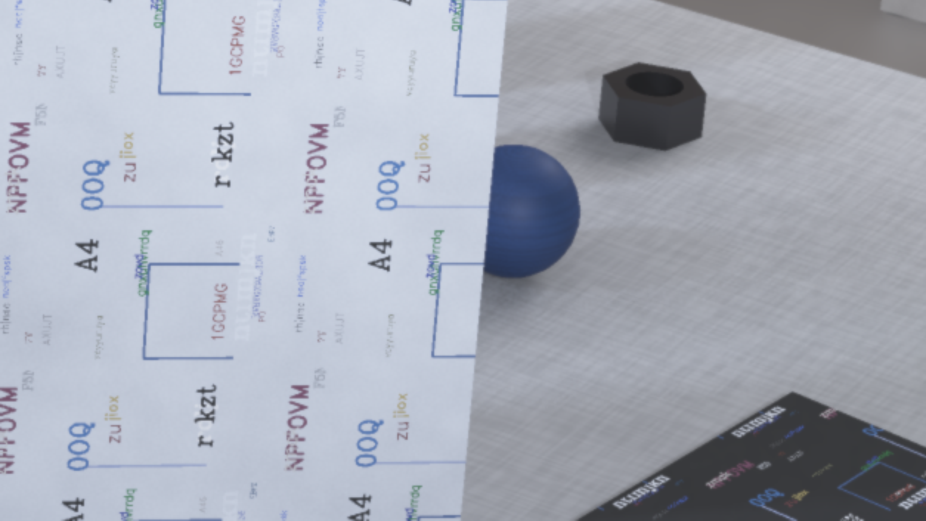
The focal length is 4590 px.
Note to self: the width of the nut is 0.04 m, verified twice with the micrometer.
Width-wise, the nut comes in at 0.04 m.
